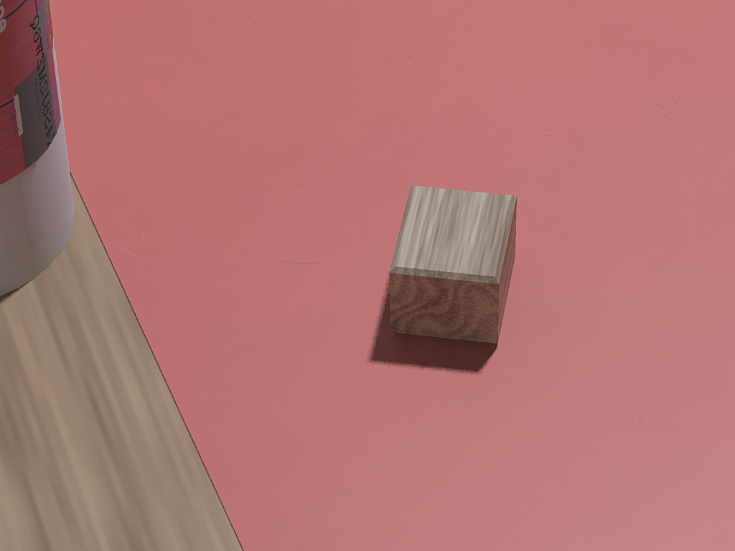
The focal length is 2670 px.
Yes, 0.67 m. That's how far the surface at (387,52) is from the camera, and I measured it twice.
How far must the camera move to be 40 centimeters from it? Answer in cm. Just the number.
27

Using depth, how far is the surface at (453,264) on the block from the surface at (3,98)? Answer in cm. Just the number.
10.3

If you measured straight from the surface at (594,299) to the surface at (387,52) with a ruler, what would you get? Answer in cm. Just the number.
10.3

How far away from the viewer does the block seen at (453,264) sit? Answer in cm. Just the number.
58.1

